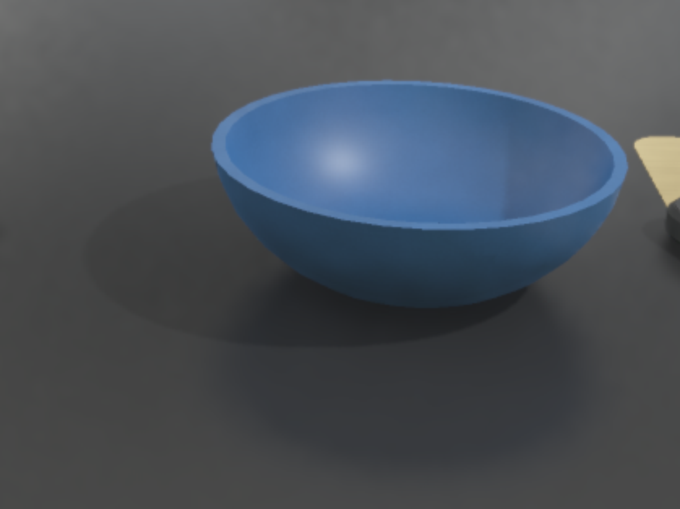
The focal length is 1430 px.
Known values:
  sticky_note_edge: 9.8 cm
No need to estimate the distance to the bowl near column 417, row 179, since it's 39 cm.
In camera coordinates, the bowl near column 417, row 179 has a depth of 39 cm.
